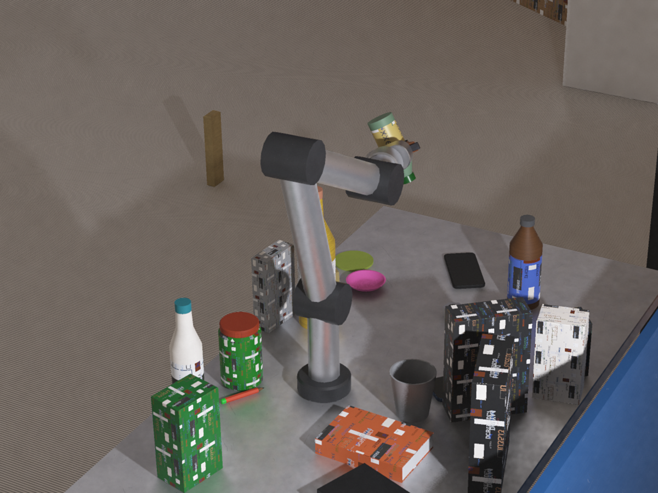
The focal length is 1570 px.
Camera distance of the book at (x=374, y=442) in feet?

Around 9.1 feet.

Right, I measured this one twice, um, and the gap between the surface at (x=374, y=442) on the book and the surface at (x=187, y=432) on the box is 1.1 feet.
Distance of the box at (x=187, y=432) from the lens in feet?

Around 8.5 feet.

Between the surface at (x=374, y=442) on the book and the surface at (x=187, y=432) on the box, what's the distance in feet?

1.1 feet.

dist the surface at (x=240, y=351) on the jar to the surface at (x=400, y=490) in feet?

Around 1.5 feet.

